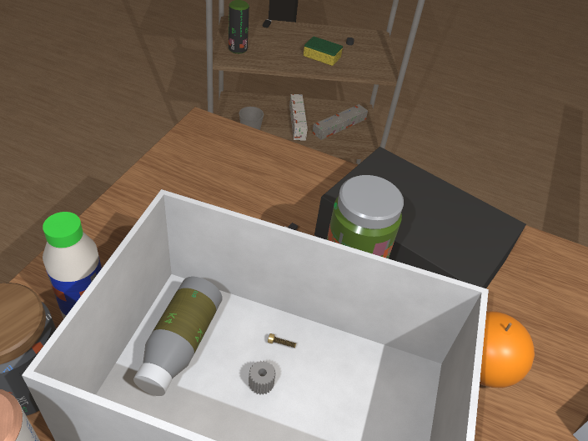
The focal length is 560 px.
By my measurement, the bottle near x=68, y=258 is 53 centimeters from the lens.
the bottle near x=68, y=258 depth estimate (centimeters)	53
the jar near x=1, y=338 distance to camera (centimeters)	46
